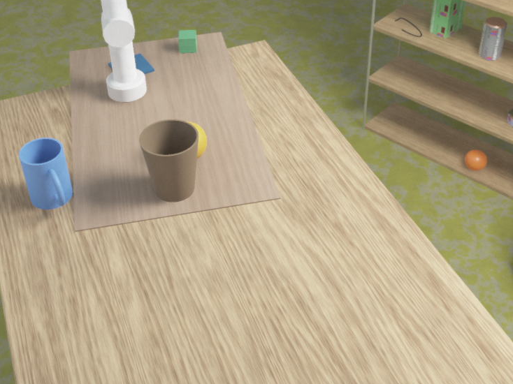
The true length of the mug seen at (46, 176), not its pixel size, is 4.3 inches.
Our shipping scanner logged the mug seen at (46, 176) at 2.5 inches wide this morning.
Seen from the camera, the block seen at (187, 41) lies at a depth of 59.2 inches.
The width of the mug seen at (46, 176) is 2.5 inches.
